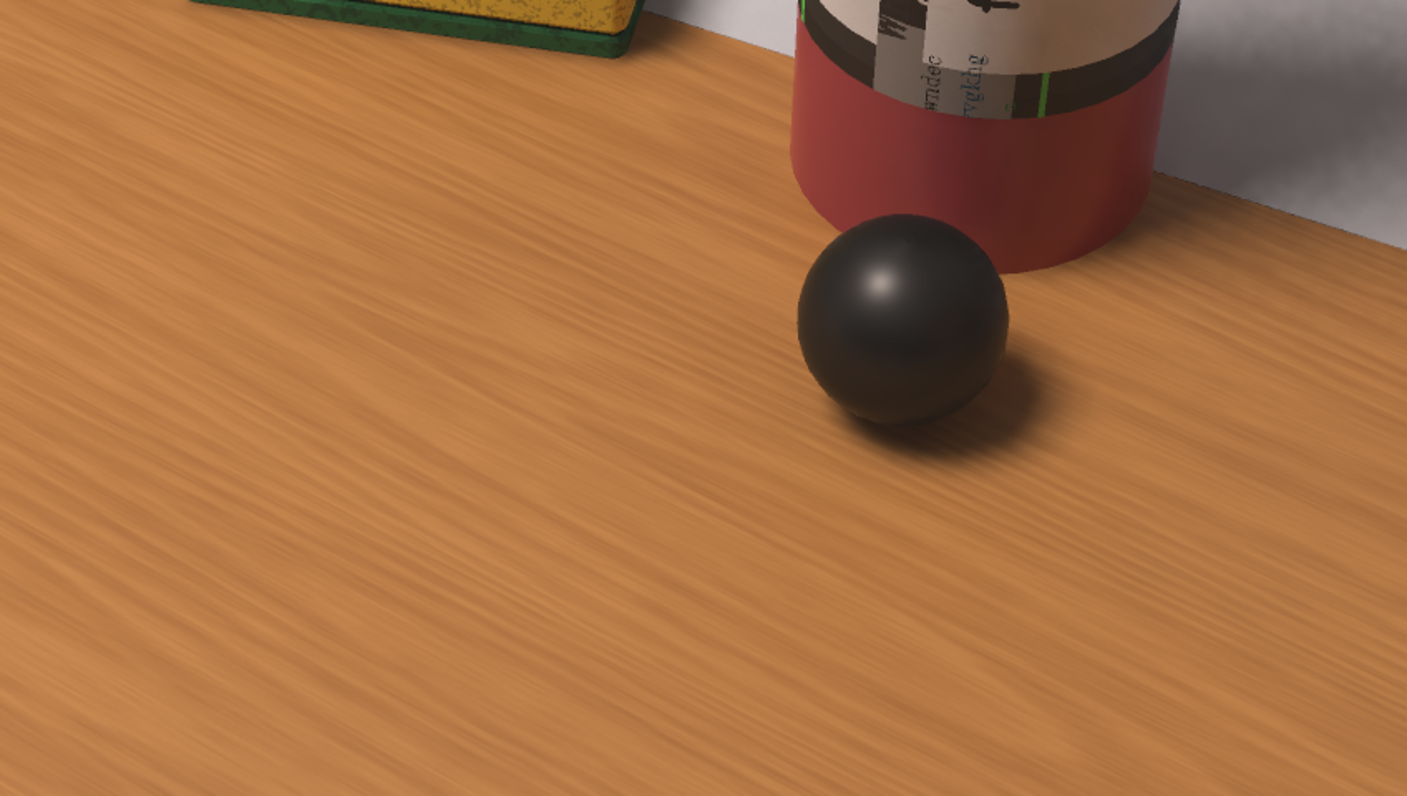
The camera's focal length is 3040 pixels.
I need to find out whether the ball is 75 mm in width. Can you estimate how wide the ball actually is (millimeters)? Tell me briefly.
I'd estimate 39 mm.
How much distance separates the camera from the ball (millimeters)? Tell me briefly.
It's roughly 552 mm from the lens.
